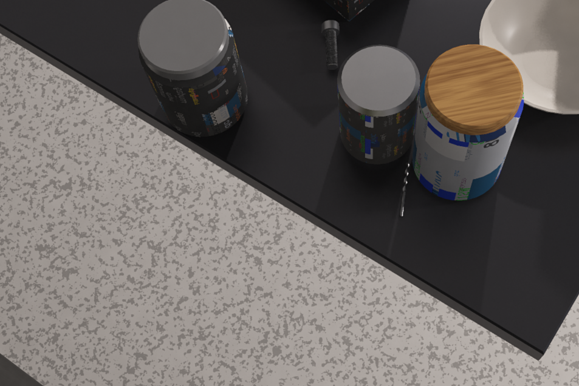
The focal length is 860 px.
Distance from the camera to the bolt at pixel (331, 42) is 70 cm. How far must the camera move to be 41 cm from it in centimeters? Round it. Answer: 29 cm
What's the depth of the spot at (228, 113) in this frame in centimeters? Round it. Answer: 67 cm
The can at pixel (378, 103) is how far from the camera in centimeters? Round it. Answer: 59 cm
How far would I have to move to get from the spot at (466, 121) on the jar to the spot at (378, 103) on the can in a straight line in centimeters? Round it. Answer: 7 cm
